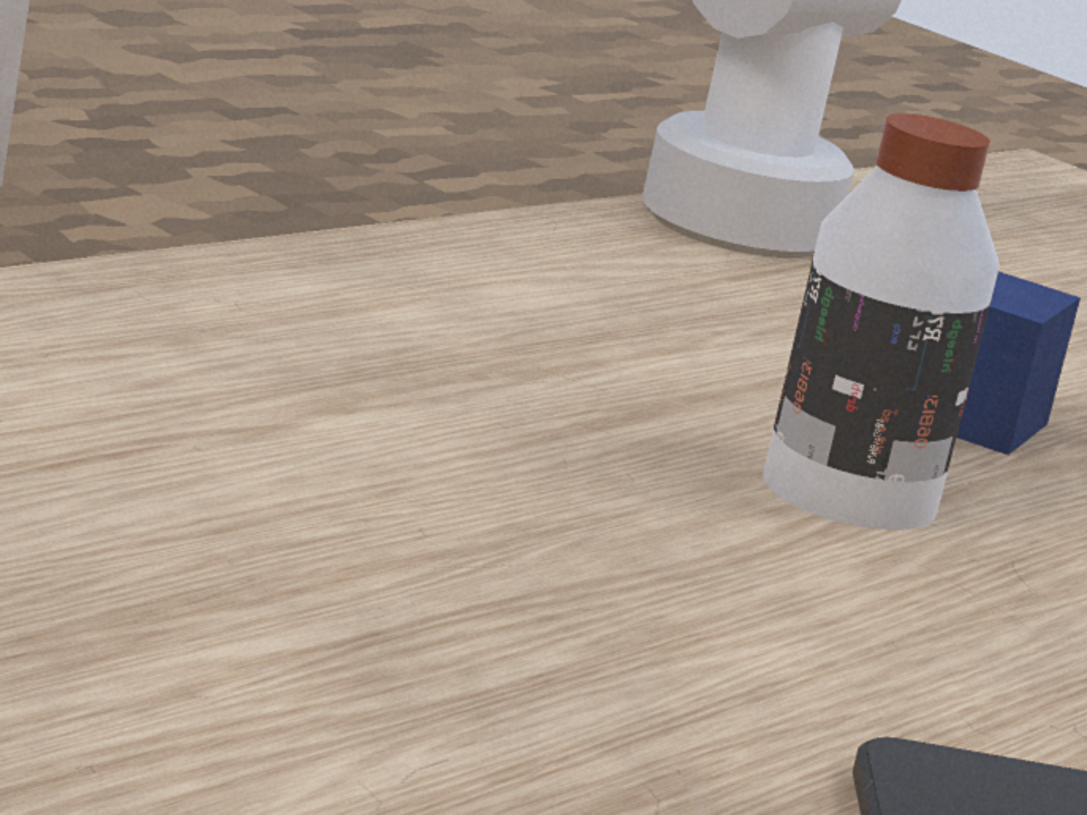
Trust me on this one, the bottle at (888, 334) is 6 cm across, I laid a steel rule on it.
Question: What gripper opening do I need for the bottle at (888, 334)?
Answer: 6 cm, going by the figure you gave.

